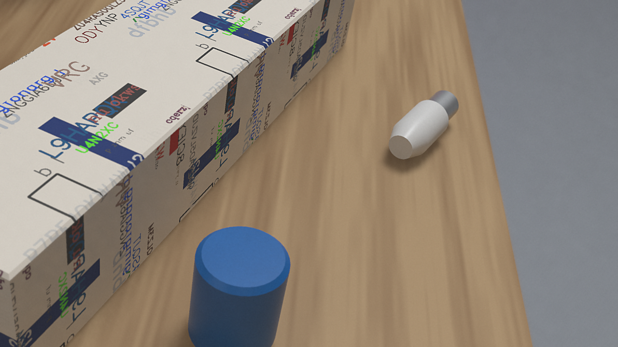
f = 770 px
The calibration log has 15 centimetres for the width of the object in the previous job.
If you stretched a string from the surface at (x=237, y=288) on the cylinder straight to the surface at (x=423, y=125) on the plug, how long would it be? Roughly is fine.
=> 11 centimetres
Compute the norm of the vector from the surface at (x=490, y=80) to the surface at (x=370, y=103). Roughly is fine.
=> 203 centimetres
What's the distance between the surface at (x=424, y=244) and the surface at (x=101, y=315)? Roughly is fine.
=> 10 centimetres
